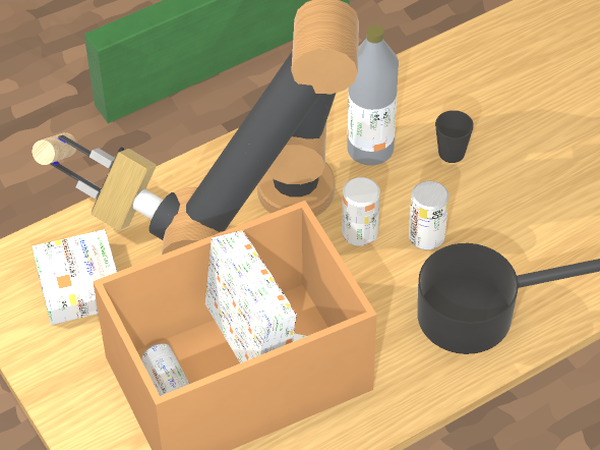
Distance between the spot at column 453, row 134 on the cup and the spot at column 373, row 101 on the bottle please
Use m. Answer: ~0.22 m
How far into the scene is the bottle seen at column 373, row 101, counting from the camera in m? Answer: ~3.05 m
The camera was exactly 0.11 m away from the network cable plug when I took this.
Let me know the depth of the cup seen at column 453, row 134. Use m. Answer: ~3.2 m
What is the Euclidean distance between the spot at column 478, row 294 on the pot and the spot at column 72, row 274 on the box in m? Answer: ~0.71 m
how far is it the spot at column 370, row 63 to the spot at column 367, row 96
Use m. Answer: ~0.07 m
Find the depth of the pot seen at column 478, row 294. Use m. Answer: ~2.99 m
